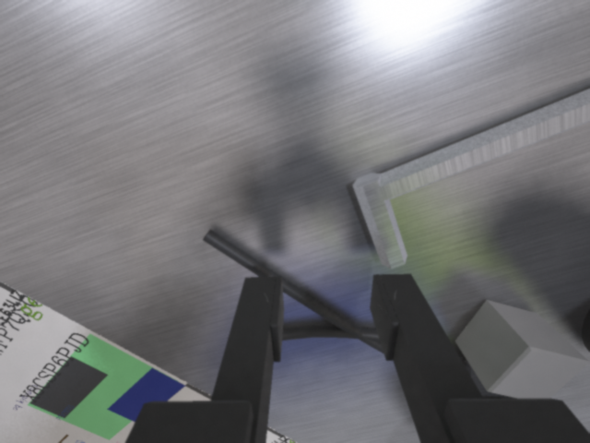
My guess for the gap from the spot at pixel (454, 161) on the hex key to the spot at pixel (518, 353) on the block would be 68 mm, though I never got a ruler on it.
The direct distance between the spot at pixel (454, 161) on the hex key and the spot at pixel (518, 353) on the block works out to 74 mm.
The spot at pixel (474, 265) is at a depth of 113 mm.
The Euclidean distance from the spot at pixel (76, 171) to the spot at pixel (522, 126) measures 143 mm.
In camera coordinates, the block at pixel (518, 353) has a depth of 101 mm.
